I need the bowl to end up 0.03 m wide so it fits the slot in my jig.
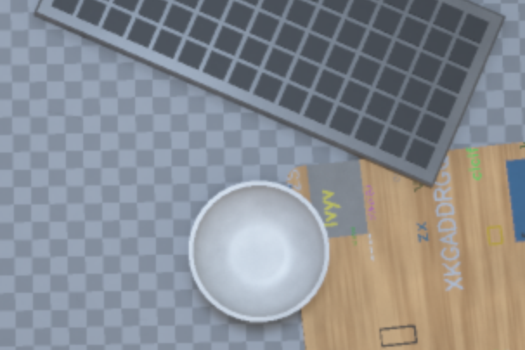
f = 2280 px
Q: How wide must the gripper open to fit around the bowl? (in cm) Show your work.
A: Distance ≈ 156.1 cm
Edges: (189, 251), (328, 251)
Size in the image = 328 - 189 = 139 px
Real size = distance × size in the image / focal length = 156.1 × 139 / 2280 = 9.5 cm
